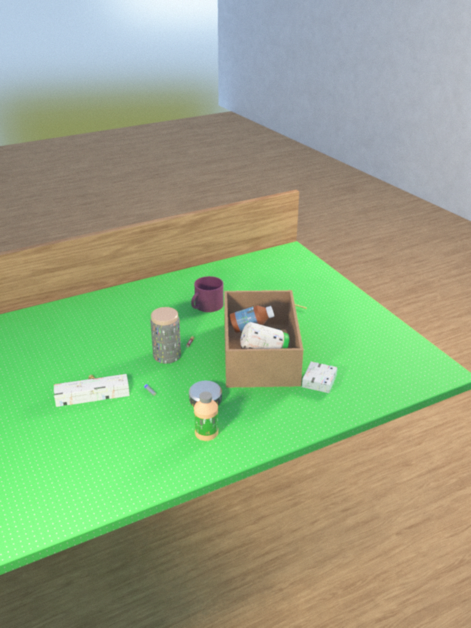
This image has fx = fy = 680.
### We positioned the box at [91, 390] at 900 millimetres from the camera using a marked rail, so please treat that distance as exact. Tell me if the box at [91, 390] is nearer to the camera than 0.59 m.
nope

